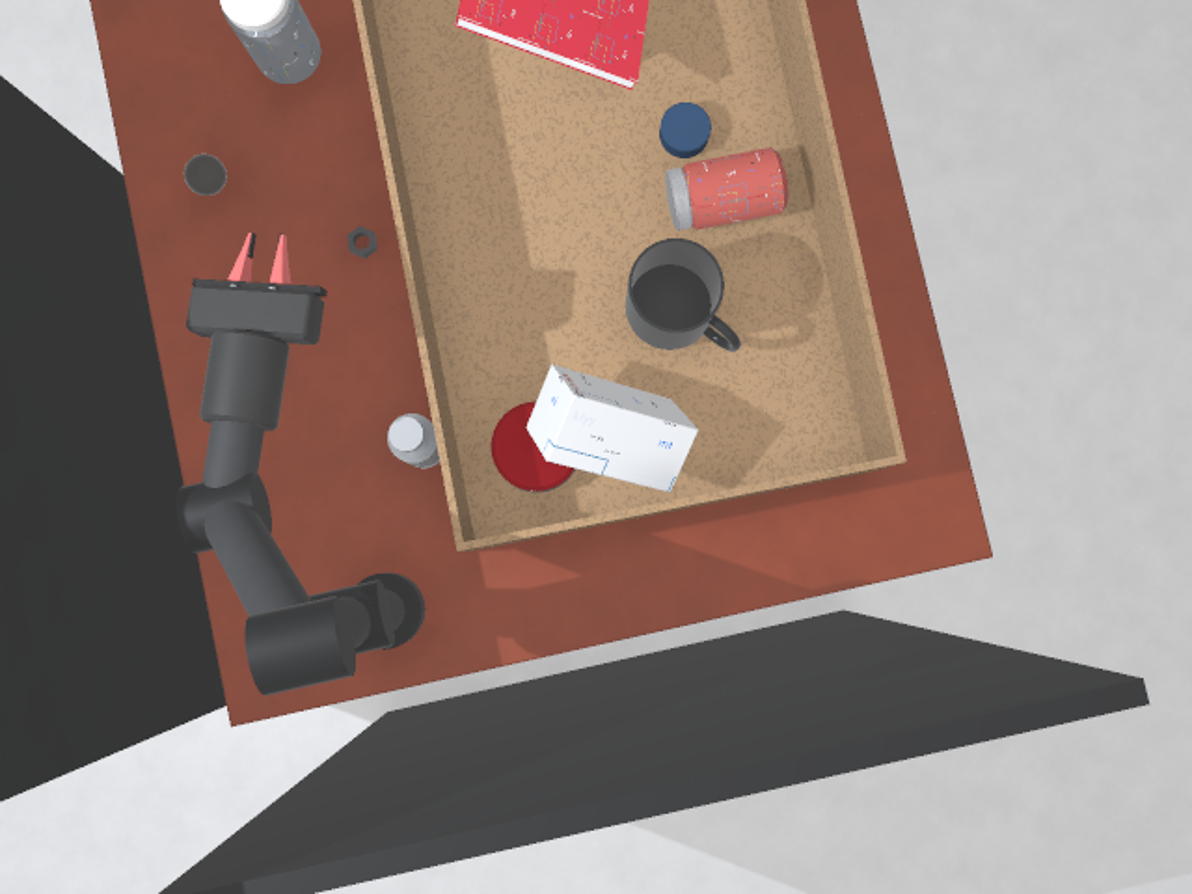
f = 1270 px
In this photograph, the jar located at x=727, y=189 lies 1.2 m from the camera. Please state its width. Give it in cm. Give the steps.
Distance from the camera: about 120.0 cm (from the question)
Edge pixels: (720, 156), (733, 222)
Size in the image = sqrt((733 - 720)^2 + (222 - 156)^2) = 67 px
Physical size = distance from the camera * size in the image / focal length = 120.0 * 67 / 1270 = 6.3 cm
